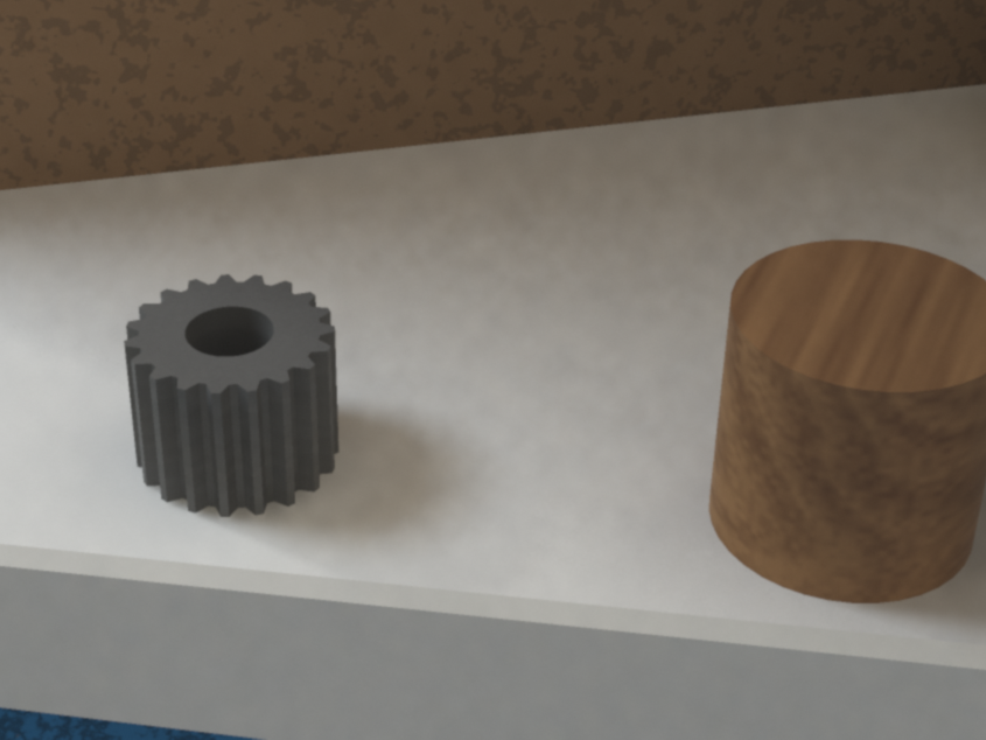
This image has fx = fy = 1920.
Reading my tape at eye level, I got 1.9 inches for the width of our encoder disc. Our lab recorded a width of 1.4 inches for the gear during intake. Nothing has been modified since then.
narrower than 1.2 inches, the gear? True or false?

False.

